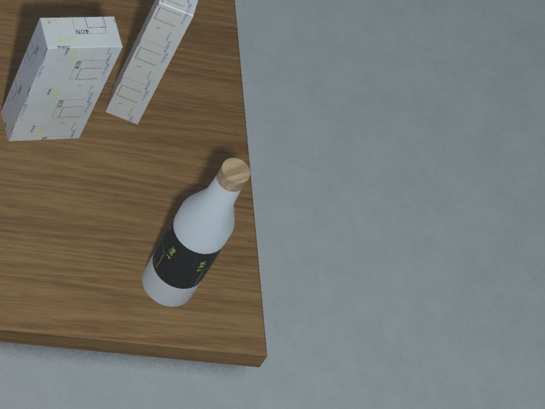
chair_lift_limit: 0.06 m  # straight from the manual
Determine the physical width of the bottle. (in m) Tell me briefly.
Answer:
The bottle has a width of 0.06 m.
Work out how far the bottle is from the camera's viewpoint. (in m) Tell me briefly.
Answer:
The depth of the bottle is 2.06 m.
